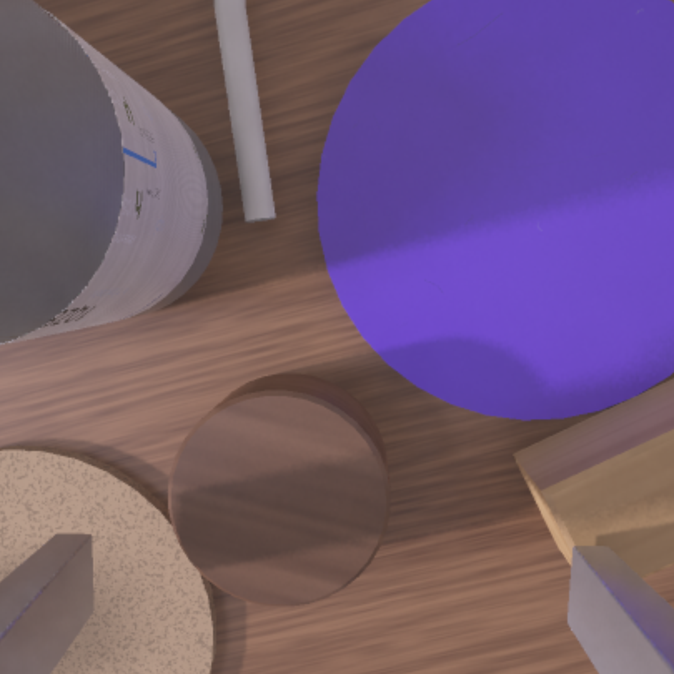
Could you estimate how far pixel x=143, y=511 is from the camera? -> 6.2 inches
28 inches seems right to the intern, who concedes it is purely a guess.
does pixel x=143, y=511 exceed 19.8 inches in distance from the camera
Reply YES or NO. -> NO
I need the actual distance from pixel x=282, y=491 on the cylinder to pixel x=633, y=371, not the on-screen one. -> 3.1 inches
